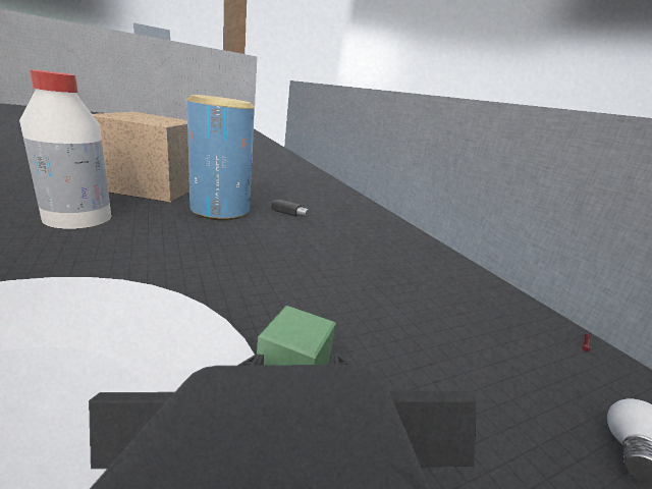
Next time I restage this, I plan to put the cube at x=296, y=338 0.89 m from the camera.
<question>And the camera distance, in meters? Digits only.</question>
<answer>0.167</answer>
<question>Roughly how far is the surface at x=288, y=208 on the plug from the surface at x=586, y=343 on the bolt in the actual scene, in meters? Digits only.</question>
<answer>0.309</answer>
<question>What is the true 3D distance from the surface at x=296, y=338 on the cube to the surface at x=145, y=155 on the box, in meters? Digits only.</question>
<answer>0.319</answer>
